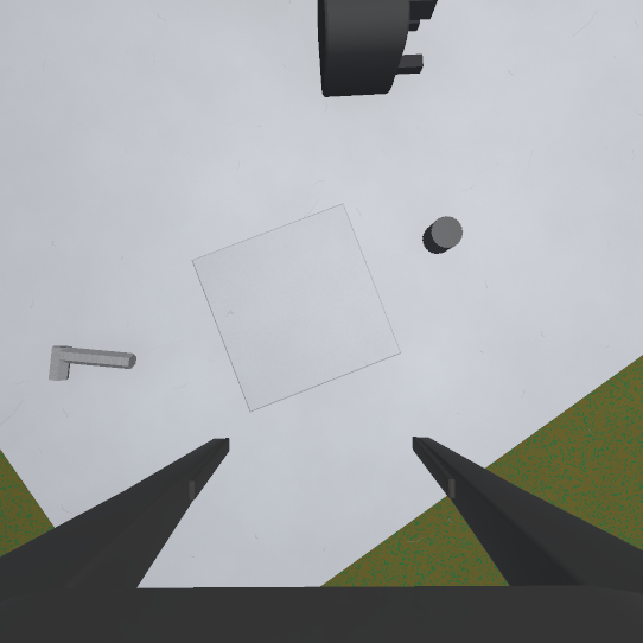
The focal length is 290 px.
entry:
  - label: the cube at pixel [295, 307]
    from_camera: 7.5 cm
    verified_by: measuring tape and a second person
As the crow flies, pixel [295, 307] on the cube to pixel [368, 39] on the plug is 8.9 cm.
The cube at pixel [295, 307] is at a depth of 7.5 cm.
